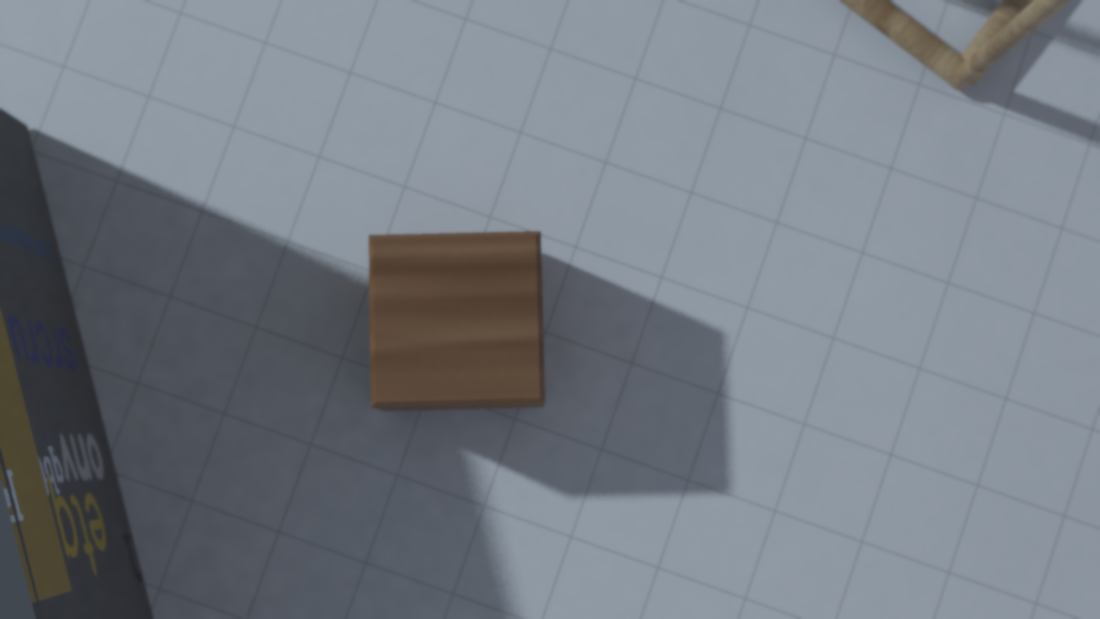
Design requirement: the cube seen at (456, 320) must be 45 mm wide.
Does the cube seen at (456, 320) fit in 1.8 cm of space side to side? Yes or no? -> No
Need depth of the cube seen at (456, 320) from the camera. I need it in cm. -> Roughly 27.2 cm.
